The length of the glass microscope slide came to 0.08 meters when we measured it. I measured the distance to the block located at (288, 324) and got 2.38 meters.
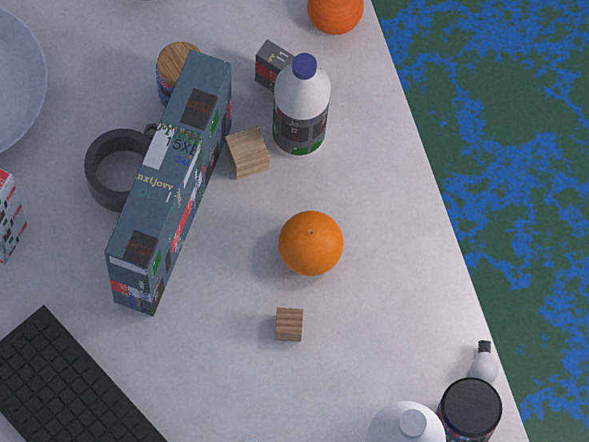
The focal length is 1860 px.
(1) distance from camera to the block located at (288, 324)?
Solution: 2.38 meters
